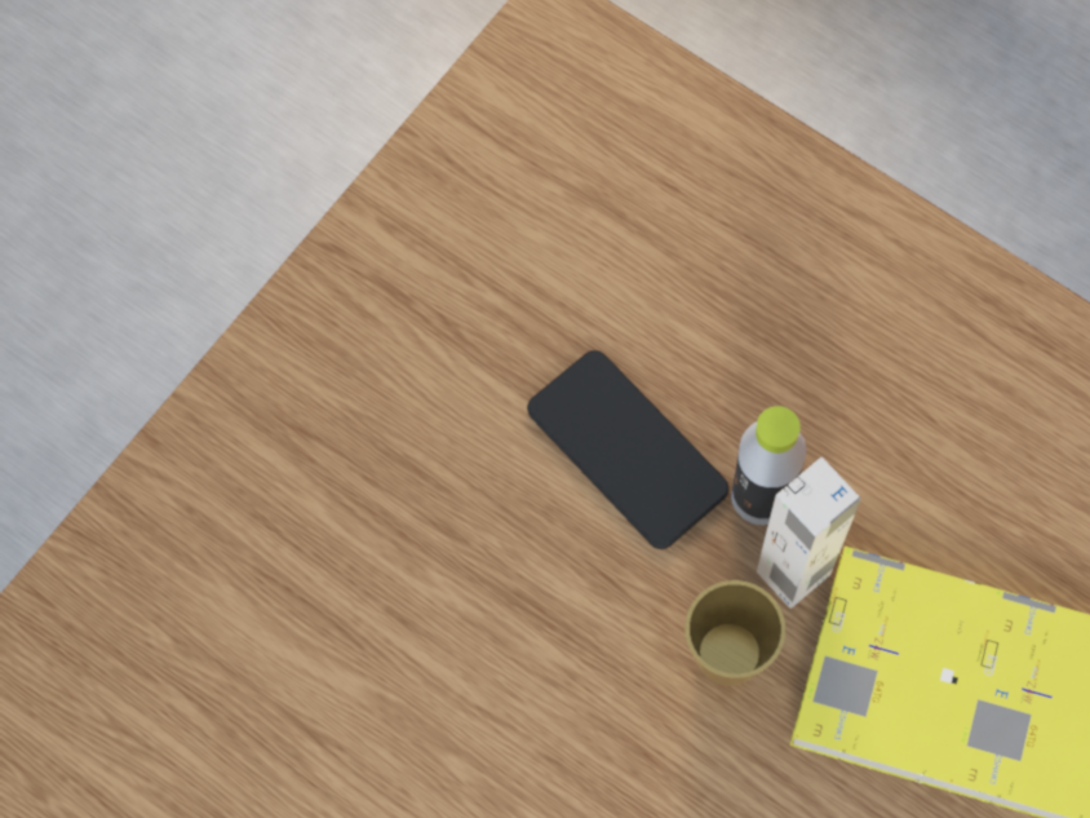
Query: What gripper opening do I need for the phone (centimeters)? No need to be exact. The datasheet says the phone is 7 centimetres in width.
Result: 7
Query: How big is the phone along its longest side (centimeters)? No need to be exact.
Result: 14
